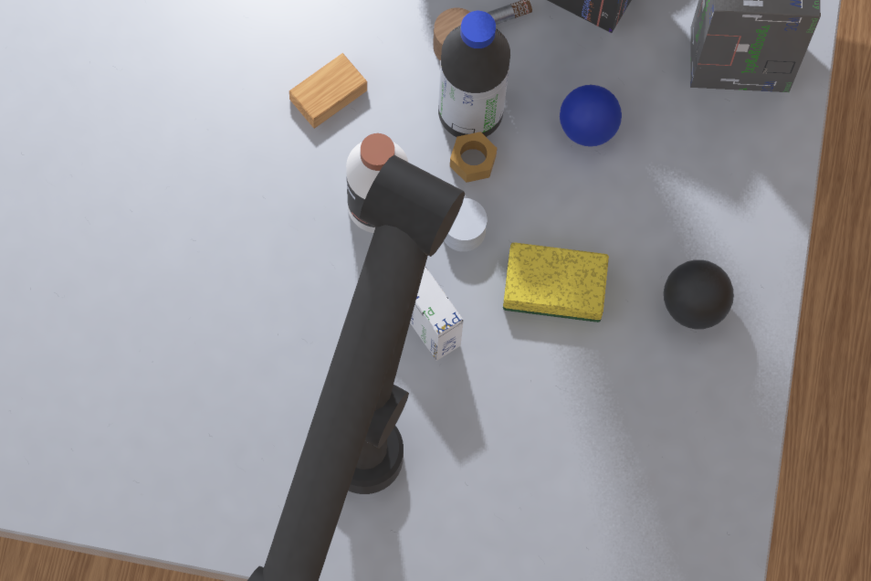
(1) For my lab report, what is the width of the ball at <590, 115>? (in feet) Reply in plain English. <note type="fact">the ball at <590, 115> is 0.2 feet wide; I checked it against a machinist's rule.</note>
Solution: 0.2 feet
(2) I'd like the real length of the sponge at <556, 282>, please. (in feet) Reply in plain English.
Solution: It's 0.3 feet long.
